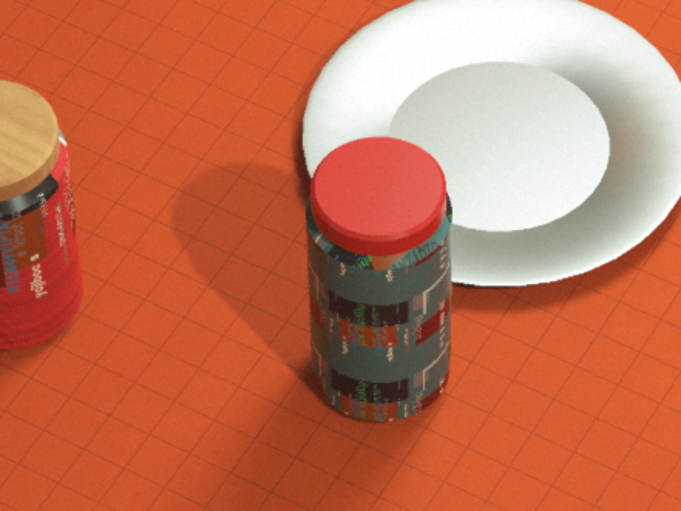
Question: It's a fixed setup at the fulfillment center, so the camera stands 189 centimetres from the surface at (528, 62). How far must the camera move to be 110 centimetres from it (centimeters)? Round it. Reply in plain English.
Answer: That would be 79 centimetres.

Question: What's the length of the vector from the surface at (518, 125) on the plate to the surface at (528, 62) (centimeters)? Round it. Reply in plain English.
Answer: Measured in 3D, the distance from the surface at (518, 125) on the plate to the surface at (528, 62) is 4 centimetres.

